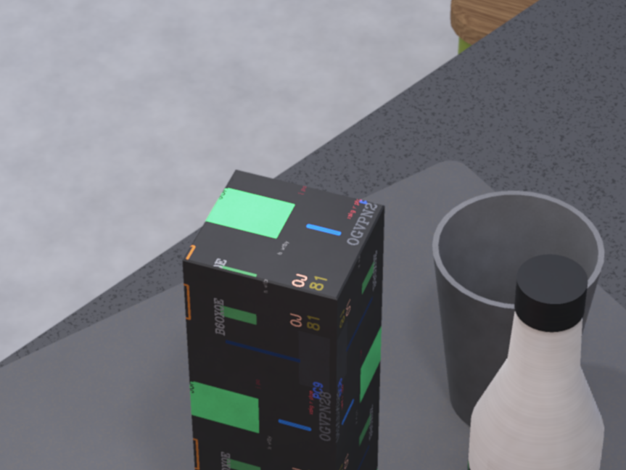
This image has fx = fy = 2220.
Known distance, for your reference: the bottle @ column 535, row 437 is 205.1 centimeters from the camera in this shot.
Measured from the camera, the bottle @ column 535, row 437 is 205.1 centimeters away.
